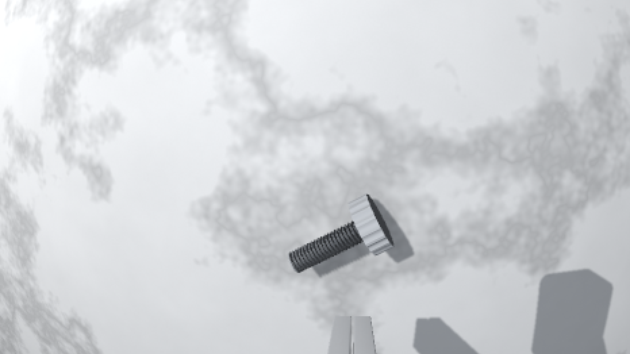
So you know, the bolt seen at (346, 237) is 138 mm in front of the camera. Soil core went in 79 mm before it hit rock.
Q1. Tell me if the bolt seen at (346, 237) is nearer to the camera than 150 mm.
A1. Yes

